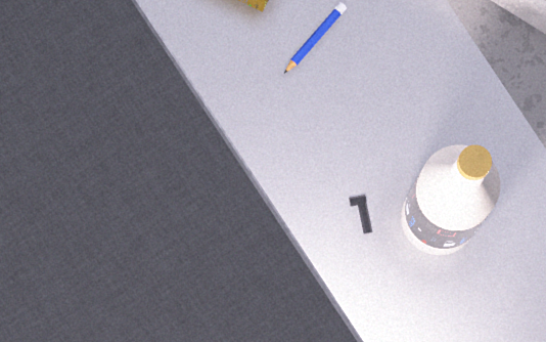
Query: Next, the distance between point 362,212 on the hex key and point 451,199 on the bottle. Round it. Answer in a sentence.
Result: Taking depth into account, point 362,212 on the hex key and point 451,199 on the bottle are 0.2 metres apart.
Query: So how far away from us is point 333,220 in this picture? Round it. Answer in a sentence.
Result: Point 333,220 is at a depth of 2.7 metres.
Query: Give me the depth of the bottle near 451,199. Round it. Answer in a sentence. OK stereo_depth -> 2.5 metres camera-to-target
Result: The camera sees the bottle near 451,199 at a depth of 2.5 metres.
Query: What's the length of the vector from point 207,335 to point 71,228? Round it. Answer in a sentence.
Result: A string stretched from point 207,335 to point 71,228 would measure 0.2 metres.
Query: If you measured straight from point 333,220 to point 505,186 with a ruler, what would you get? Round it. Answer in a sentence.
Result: As the crow flies, point 333,220 to point 505,186 is 0.2 metres.
